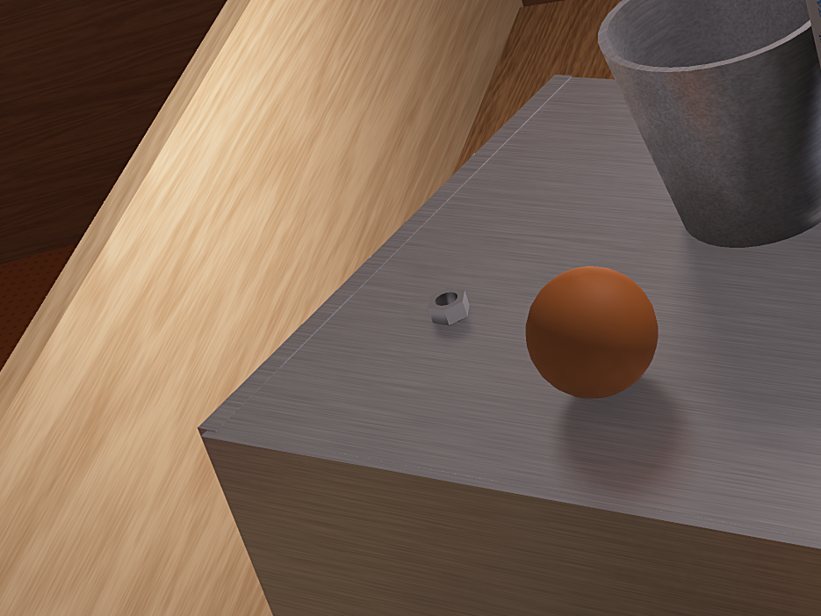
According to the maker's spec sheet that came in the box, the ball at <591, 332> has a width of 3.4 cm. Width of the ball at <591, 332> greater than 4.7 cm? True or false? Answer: false
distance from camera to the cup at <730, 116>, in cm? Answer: 66.2 cm
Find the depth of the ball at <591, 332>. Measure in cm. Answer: 62.8 cm
